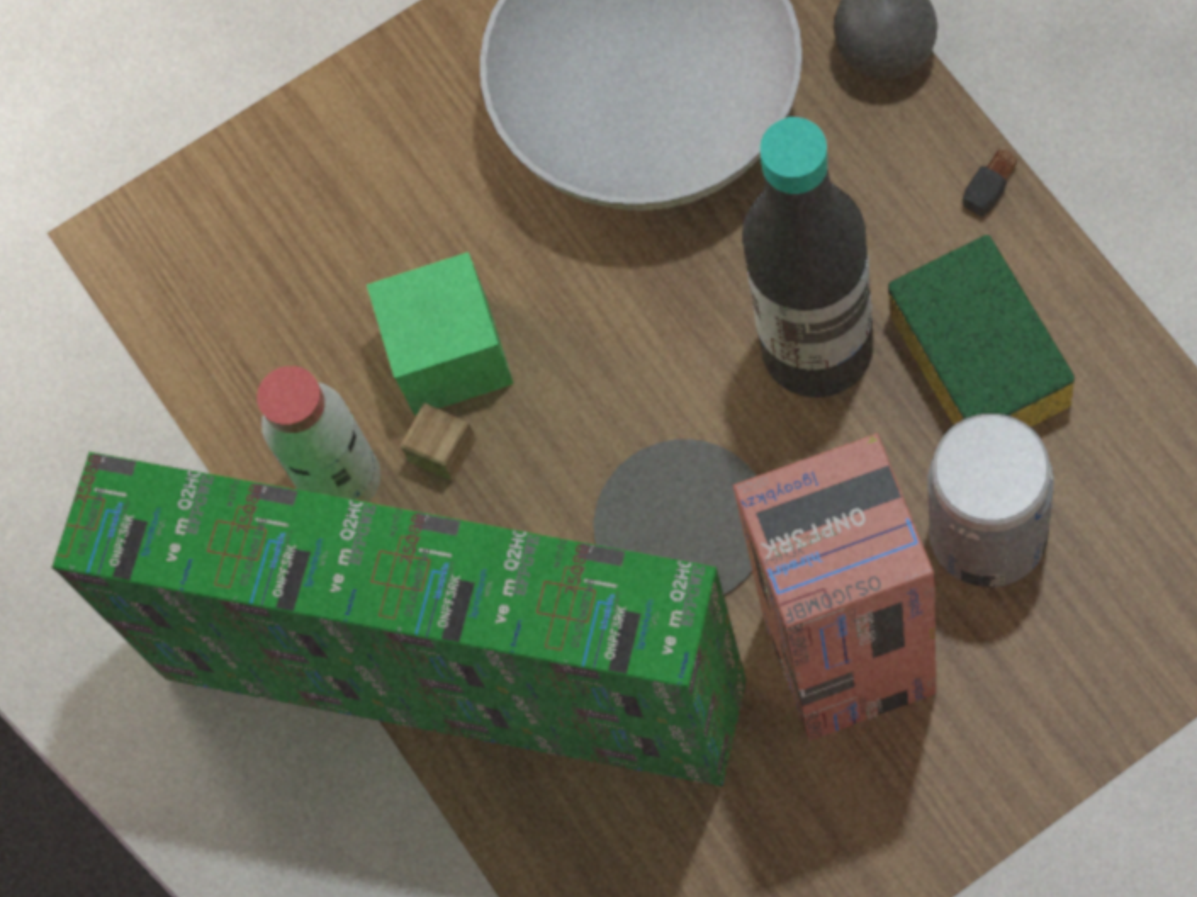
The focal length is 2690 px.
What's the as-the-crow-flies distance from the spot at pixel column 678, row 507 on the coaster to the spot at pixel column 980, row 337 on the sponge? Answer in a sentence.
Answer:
Going straight from the spot at pixel column 678, row 507 on the coaster to the spot at pixel column 980, row 337 on the sponge covers 0.18 metres.
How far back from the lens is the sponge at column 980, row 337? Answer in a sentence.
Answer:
The depth of the sponge at column 980, row 337 is 1.38 metres.
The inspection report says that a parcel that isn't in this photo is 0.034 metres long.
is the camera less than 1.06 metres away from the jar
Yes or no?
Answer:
no
